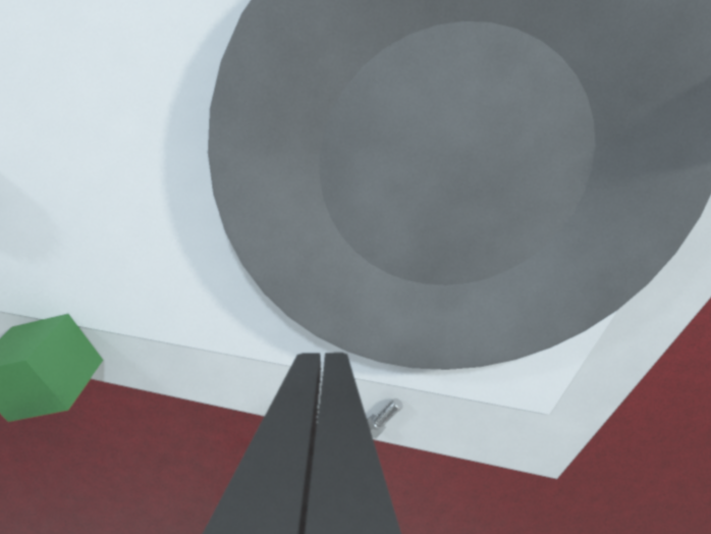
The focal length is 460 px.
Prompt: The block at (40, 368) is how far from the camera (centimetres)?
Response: 25

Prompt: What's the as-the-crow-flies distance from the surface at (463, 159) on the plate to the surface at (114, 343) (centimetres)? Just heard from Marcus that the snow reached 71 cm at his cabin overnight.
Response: 23

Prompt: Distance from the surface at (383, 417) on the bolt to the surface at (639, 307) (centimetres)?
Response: 17

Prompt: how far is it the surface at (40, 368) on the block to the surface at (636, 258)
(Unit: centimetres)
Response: 31

